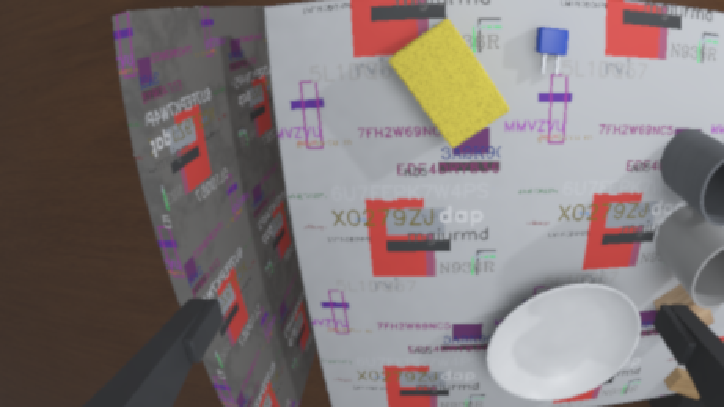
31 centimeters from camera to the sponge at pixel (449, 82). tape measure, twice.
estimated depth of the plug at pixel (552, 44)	29.9 centimeters
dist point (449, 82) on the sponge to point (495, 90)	3.5 centimeters
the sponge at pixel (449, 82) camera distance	31 centimeters
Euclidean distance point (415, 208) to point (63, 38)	143.4 centimeters
